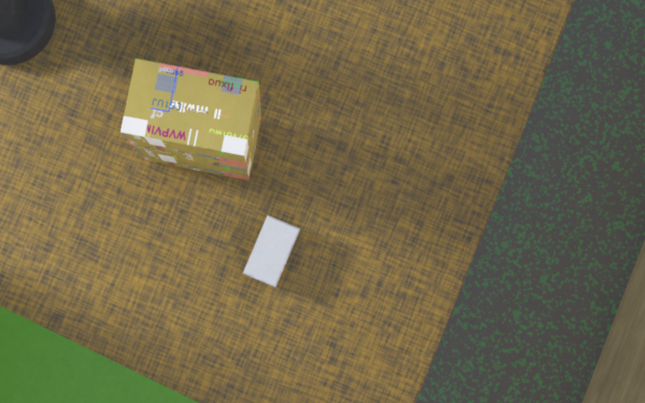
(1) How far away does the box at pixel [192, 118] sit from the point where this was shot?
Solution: Its depth is about 34 in.
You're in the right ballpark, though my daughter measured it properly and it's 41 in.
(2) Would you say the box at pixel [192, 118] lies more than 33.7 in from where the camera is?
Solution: Yes.
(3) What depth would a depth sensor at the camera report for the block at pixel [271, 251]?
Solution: Depth: 47.4 in.
